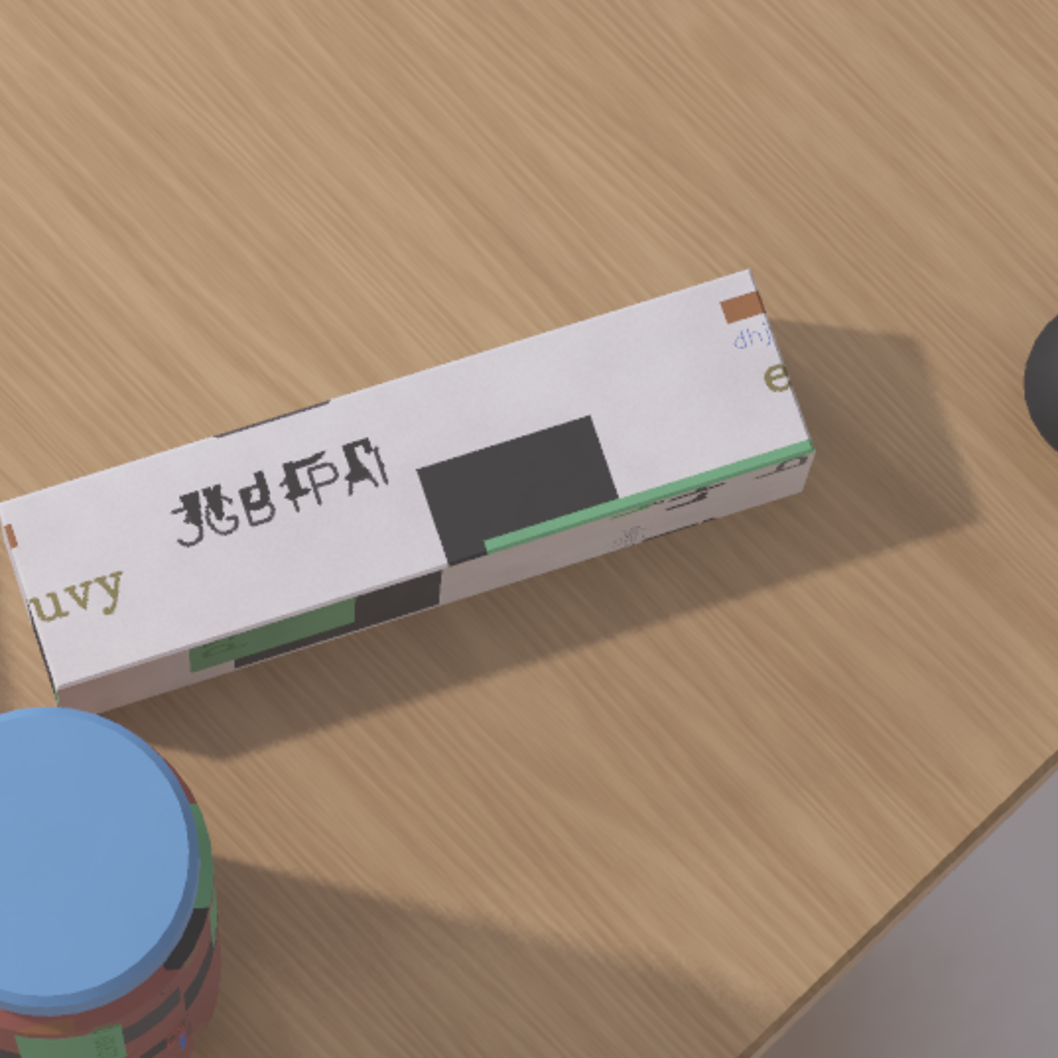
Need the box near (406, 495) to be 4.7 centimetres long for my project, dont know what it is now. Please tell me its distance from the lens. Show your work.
Real size ~ 17.9 cm
Edge pixels: (29, 614), (789, 377)
Size in pixels = sqrt((789 - 29)**2 + (614 - 377)**2) = 796 px
Focal length ~ 5560 px
Depth = focal length * real size / size in pixels = 5560 * 17.9 / 796 = 125.0 cm
